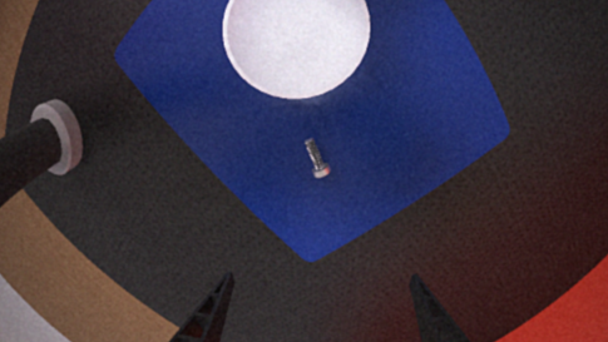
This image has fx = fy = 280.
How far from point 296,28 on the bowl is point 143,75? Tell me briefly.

roughly 0.145 m

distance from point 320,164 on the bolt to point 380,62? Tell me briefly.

~0.098 m

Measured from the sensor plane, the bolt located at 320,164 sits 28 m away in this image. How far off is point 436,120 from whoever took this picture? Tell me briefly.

The camera is 0.218 m from point 436,120.

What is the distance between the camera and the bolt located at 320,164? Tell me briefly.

28 m can't be right. It looks like about 0.233 m.

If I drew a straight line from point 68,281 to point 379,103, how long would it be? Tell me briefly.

About 2.645 m apart.

